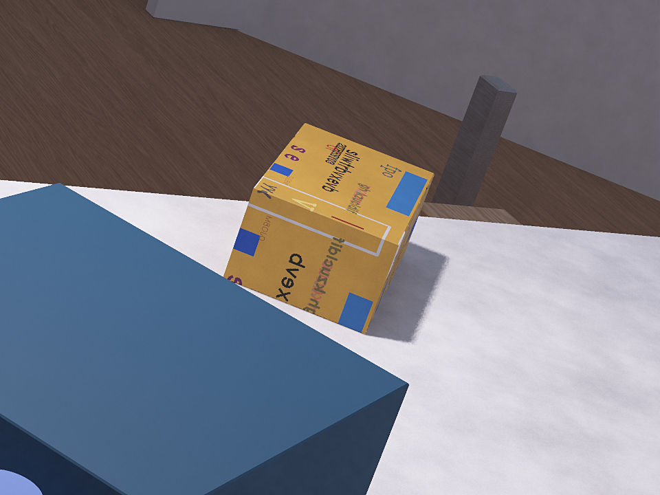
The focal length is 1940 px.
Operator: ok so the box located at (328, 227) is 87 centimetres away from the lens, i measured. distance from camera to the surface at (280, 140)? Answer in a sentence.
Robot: The depth is 278.1 centimetres.
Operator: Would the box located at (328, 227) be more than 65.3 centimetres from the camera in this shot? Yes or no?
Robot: Yes.
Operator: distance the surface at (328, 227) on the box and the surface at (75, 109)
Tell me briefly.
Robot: Straight line: 179.8 centimetres.
